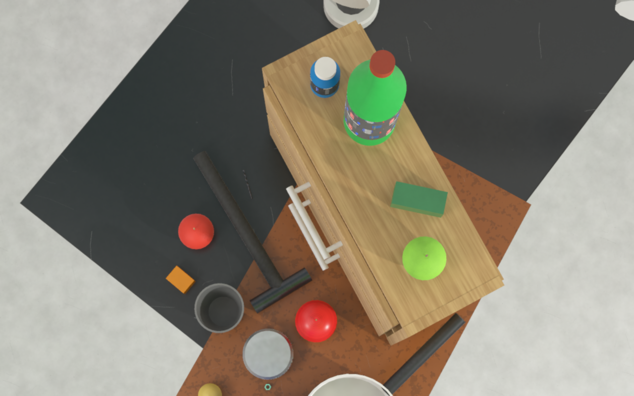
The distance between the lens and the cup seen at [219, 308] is 1.94 m.
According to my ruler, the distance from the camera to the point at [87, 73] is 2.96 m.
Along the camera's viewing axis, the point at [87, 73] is 2.96 m out.
